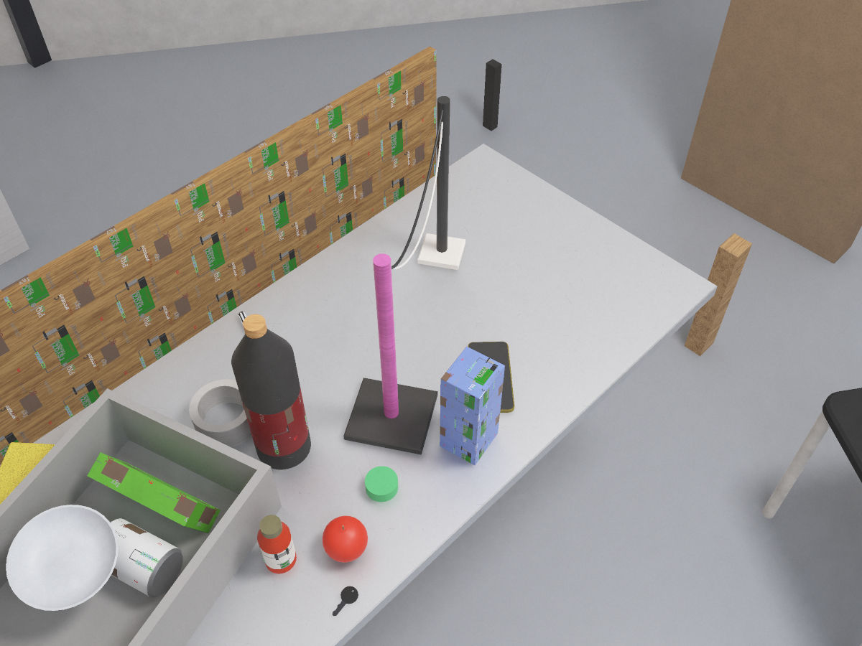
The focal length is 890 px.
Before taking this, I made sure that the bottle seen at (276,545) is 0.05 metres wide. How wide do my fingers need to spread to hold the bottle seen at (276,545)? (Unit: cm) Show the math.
True span = 5.0 cm (as stated)
So the width is 5.0 cm.
